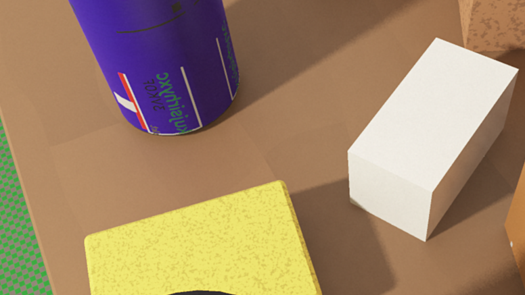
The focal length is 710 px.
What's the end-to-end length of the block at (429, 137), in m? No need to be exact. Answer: 0.08 m
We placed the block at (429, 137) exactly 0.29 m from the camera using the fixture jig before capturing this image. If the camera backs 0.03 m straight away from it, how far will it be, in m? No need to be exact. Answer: 0.32 m
